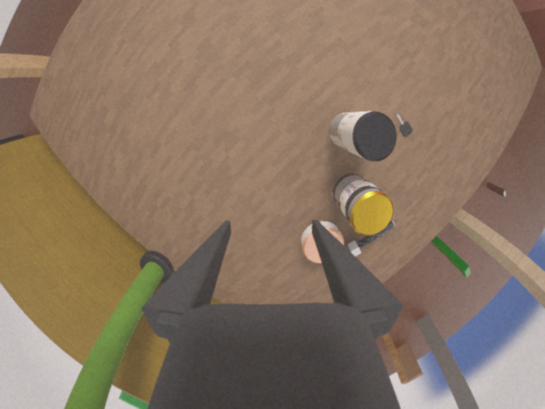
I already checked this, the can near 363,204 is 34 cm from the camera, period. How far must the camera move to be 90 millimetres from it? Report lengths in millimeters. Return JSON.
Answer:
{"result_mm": 250}
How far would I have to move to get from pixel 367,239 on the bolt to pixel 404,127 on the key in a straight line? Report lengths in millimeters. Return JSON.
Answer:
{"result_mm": 289}
